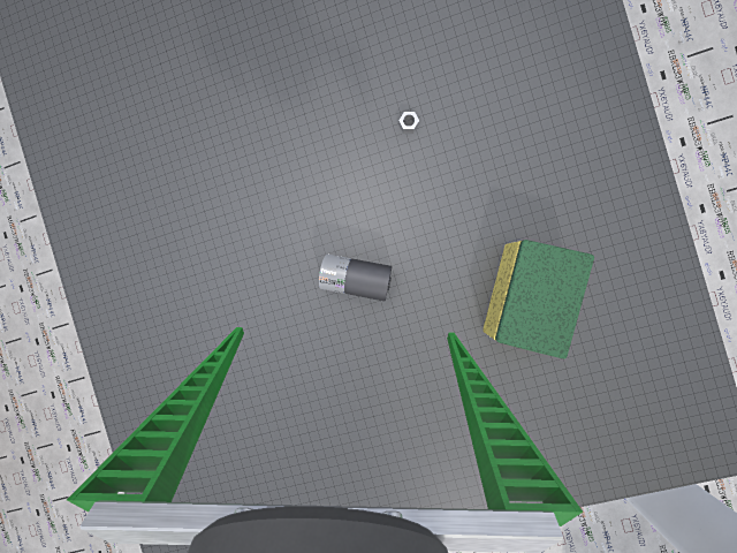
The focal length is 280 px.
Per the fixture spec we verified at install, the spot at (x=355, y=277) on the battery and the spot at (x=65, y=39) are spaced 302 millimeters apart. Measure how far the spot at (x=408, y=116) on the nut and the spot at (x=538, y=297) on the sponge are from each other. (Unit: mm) 148
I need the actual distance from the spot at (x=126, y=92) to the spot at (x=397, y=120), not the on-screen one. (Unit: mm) 214
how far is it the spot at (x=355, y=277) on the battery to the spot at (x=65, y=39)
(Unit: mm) 302
